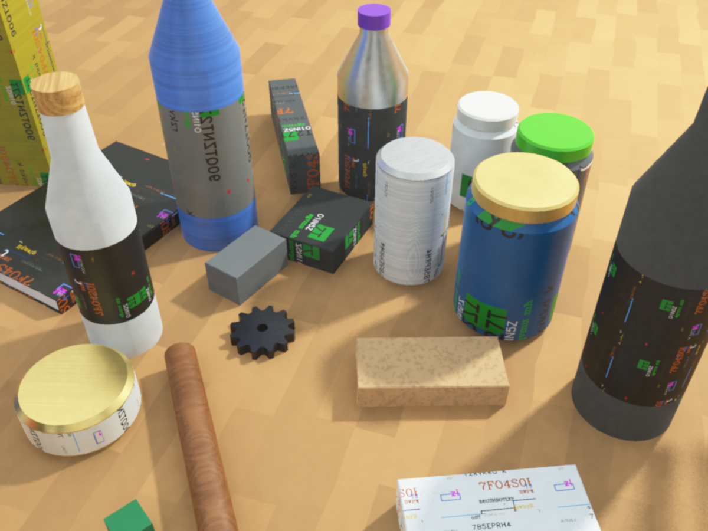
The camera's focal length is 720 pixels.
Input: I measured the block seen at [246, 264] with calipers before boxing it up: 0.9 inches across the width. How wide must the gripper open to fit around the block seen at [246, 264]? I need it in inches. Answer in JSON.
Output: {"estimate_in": 0.9}
